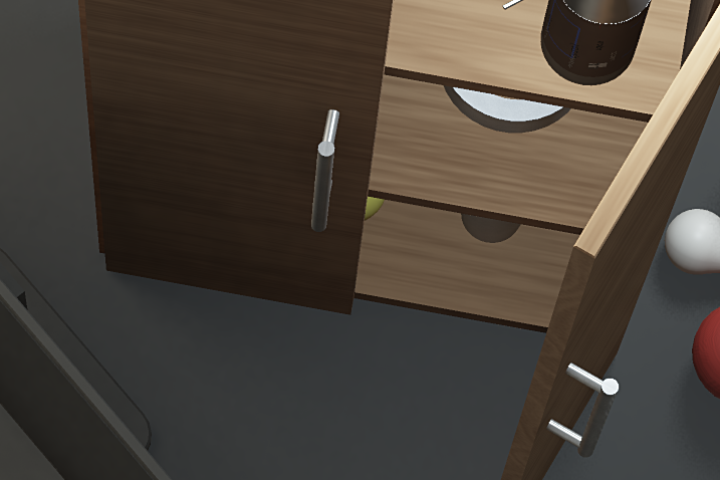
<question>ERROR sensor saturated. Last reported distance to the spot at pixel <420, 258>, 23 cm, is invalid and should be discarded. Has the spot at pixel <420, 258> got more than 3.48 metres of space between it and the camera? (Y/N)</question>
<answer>N</answer>
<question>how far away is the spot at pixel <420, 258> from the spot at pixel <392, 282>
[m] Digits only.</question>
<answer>0.03</answer>
